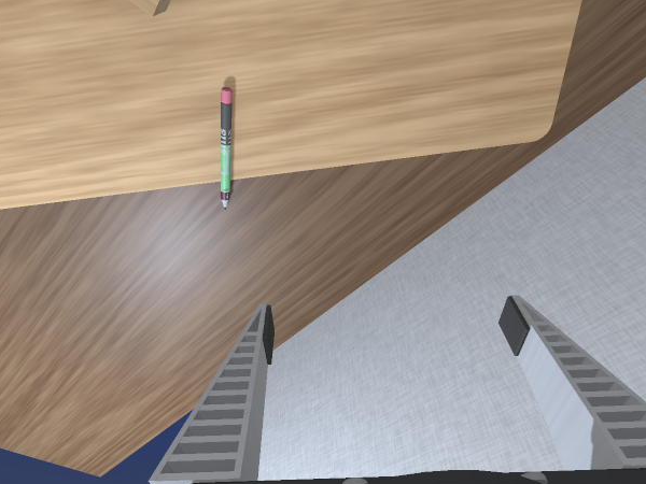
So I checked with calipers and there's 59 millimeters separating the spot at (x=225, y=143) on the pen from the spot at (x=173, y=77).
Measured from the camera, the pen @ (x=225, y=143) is 311 millimeters away.
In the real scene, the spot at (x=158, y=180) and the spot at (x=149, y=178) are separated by 8 millimeters, point to point.
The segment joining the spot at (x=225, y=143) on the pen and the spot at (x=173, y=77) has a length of 59 millimeters.
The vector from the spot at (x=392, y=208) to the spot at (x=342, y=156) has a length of 72 millimeters.
